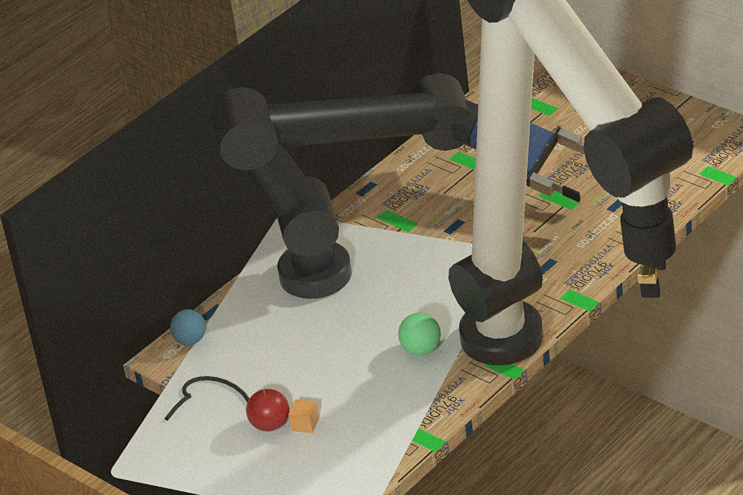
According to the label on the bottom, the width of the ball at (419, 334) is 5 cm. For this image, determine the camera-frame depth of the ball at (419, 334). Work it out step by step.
Actual span = 5.0 cm (as stated)
Opposite edges: (404, 319), (434, 348)
Span in the image = sqrt((434 - 404)**2 + (348 - 319)**2) = 42 px
Focal length ~ 2570 px
Distance from the camera = focal length * actual span / span in the image = 2570 * 5.0 / 42 = 306.0 cm
